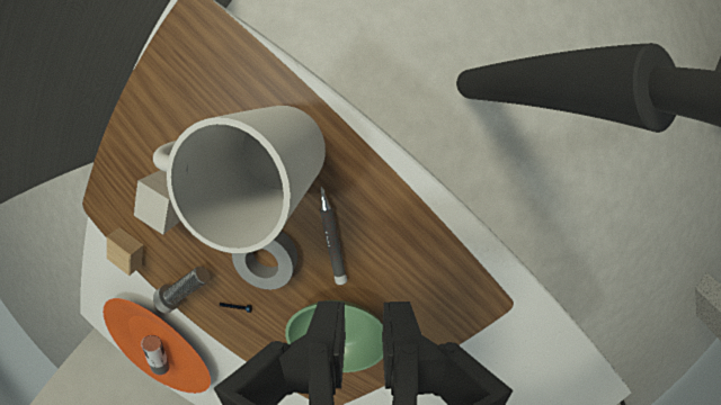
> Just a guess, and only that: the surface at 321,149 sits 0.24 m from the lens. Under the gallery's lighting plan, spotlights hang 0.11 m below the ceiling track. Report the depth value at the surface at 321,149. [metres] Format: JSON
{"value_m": 0.214}
